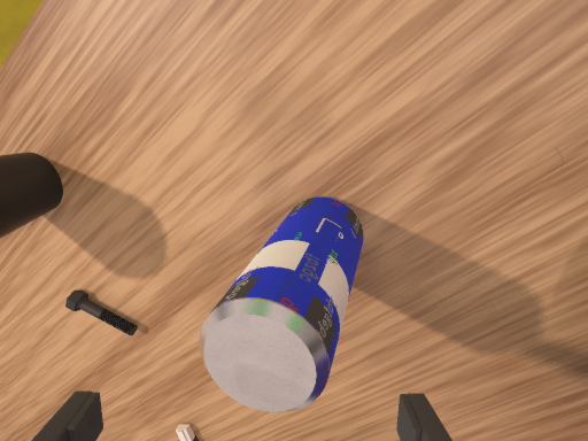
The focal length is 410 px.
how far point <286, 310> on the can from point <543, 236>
18 centimetres.
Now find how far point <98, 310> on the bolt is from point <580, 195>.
36 centimetres.
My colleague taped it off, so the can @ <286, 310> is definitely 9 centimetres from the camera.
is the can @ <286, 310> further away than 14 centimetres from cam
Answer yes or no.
No.
